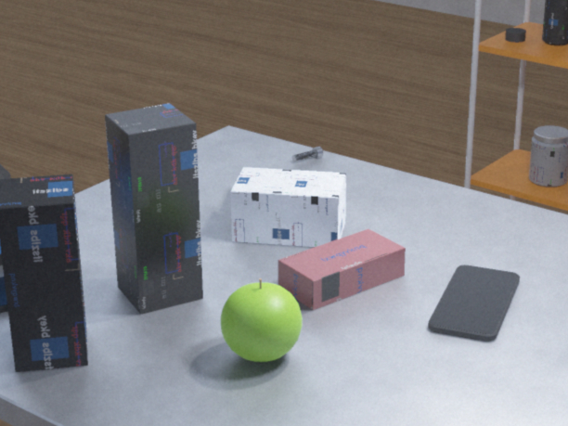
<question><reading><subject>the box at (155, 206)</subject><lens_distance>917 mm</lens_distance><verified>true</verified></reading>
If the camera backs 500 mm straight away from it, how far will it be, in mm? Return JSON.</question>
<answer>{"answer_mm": 1417}</answer>
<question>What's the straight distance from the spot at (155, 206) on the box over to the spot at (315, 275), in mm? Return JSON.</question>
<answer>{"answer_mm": 140}</answer>
